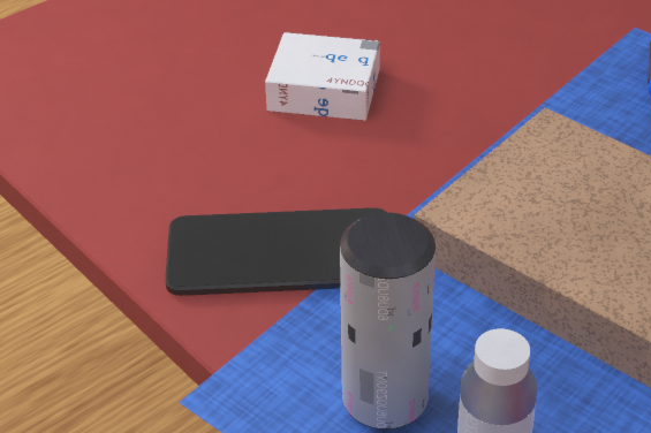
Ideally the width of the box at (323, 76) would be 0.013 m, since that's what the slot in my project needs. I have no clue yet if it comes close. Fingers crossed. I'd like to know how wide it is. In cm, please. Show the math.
Depth: about 104.2 cm
Edge pixels: (270, 70), (376, 81)
Apparent span = sqrt((376 - 270)^2 + (81 - 70)^2) = 107 px
Focal length: about 1320 px
True span = depth * apparent span / focal length = 104.2 * 107 / 1320 = 8.4 cm
